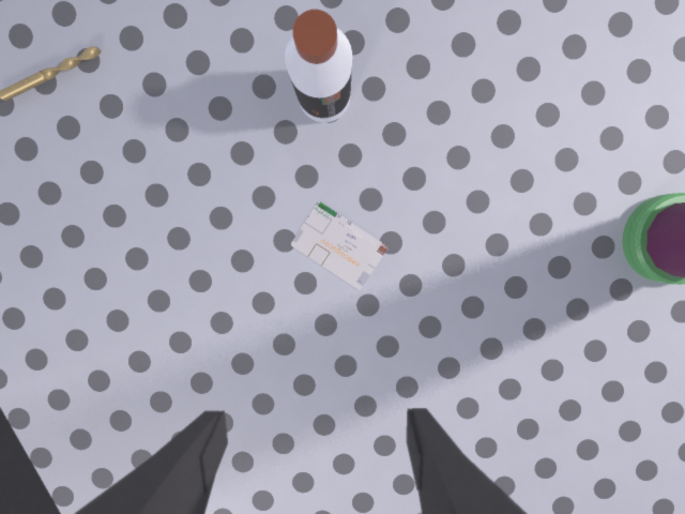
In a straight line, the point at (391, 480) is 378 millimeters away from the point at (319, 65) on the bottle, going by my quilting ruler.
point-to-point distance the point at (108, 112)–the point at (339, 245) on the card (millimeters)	246
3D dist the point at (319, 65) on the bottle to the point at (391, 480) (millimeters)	378
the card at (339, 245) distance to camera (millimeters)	359
